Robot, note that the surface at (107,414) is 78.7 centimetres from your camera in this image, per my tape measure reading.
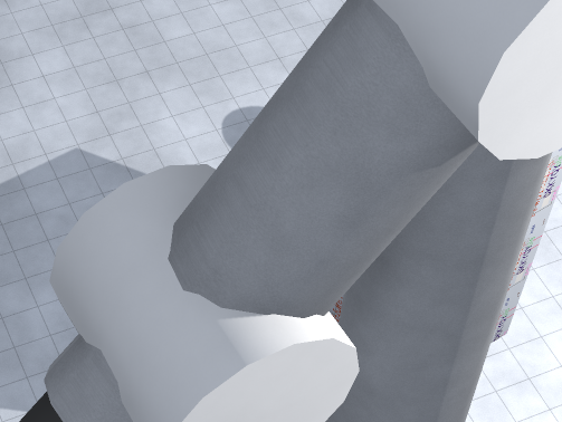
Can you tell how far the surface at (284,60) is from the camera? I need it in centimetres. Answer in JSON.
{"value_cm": 178.1}
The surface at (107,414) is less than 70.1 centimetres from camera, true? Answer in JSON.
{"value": false}
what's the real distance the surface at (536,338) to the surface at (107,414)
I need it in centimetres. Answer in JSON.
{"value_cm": 84.3}
